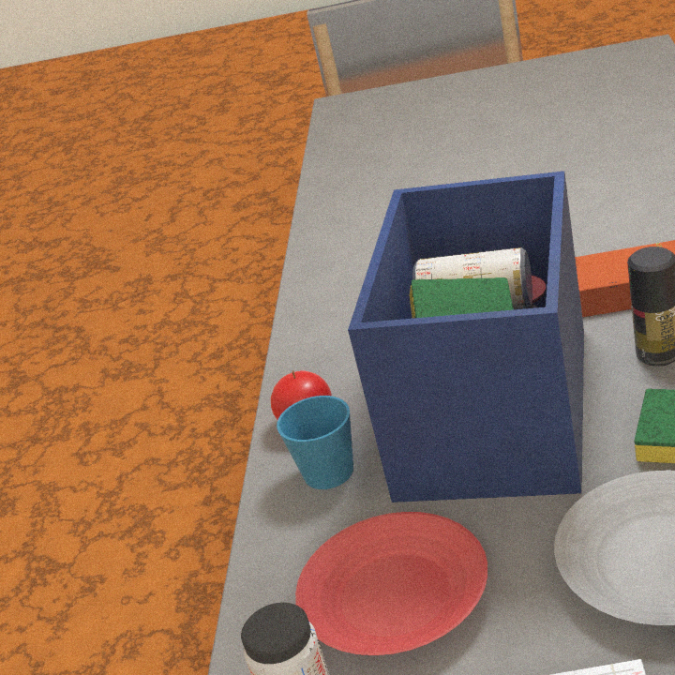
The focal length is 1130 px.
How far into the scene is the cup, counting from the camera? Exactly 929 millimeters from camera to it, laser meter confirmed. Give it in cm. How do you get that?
Distance from the camera ≈ 92.9 cm (given)
There's nothing to calculate: the depth is 92.9 cm.
